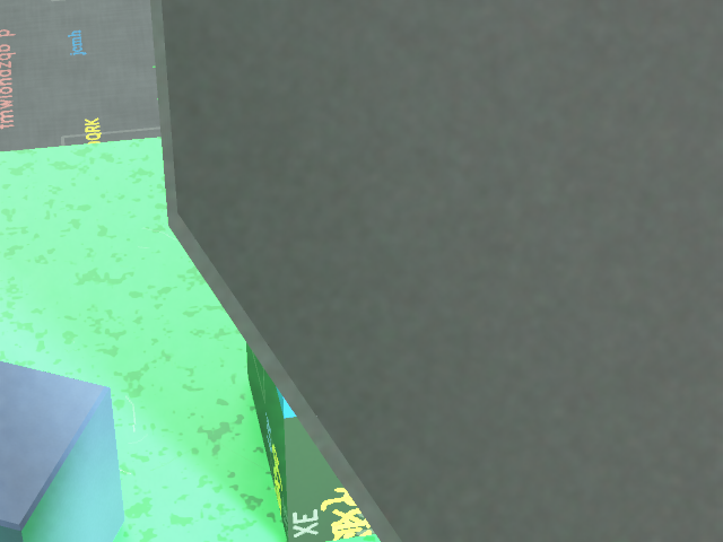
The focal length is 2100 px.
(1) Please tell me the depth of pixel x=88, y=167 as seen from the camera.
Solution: I'd estimate 0.736 m.
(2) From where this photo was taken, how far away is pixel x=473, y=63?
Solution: 0.332 m or so.
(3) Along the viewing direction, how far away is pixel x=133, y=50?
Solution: Pixel x=133, y=50 sits about 2.386 m away.
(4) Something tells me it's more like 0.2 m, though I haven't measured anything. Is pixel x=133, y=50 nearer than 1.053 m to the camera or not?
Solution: No.
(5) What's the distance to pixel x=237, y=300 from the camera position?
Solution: Depth: 0.491 m.
